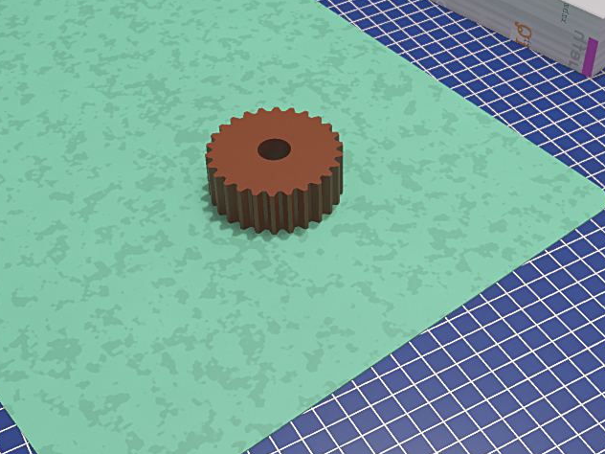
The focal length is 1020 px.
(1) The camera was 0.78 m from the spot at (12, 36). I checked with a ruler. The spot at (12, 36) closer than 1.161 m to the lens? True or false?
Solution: True.
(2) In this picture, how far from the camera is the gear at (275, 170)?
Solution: The camera depth at the gear at (275, 170) is 0.614 m.
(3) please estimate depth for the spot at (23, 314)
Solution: Relative to the camera, the spot at (23, 314) sits at a depth of 0.579 m.
